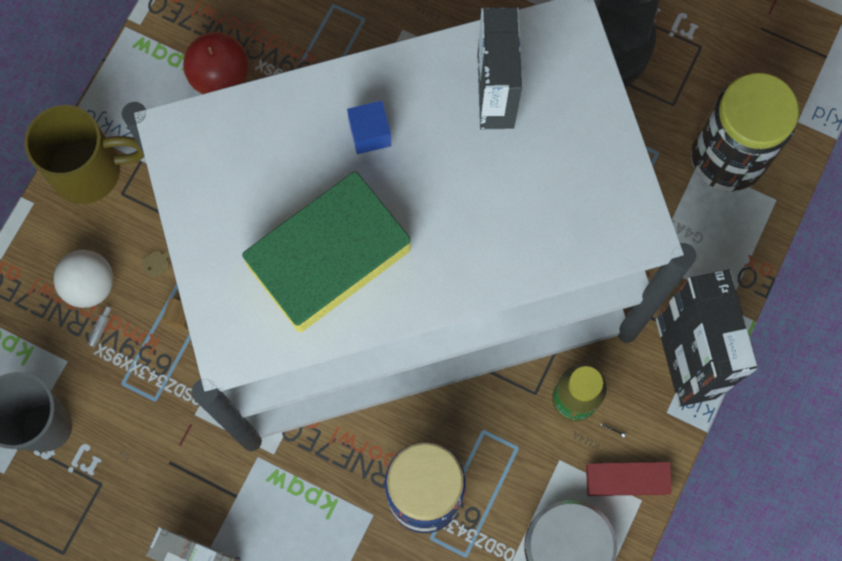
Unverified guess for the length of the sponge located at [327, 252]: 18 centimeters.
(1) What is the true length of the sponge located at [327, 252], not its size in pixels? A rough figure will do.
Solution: Estimated 11 centimeters.
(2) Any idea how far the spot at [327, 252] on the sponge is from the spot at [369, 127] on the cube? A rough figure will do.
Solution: Close to 11 centimeters.
